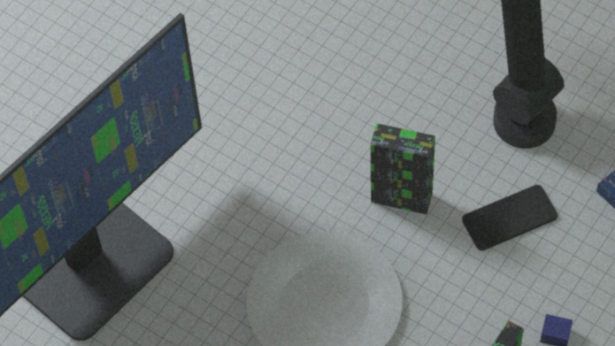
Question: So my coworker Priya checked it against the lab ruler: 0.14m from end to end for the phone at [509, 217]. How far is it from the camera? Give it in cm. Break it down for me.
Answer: Real size = 14.0 cm (your figure)
Edges: (469, 234), (550, 200)
Apparent size = sqrt((550 - 469)**2 + (234 - 200)**2) = 88 px
Focal length ~ 1930 px
Distance from the camera = focal length * real size / apparent size = 1930 * 14.0 / 88 = 307.0 cm
